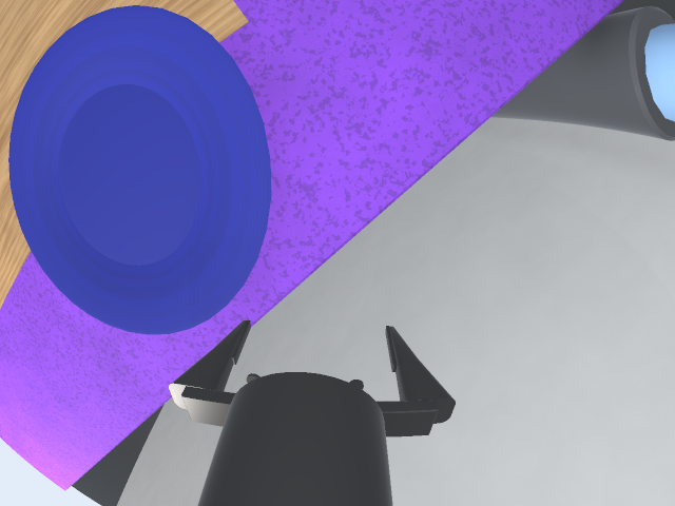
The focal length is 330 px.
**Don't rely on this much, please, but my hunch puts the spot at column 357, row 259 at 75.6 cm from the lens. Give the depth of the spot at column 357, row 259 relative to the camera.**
about 52.9 cm

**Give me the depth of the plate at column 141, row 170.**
about 15.1 cm

